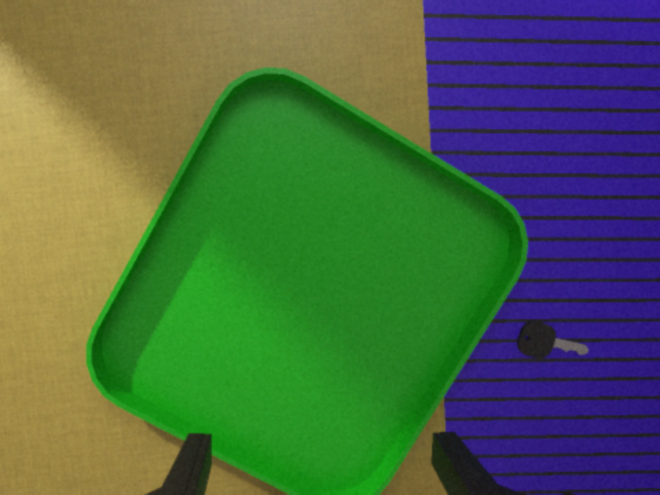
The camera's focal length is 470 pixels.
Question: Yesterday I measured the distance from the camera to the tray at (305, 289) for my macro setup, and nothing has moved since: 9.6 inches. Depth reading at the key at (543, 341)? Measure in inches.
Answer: It's 10.3 inches away.

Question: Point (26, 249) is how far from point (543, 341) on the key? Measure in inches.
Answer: It comes to 10.8 inches.

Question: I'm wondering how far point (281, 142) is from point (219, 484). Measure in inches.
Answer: It comes to 7.3 inches.

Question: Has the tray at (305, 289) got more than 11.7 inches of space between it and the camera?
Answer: no

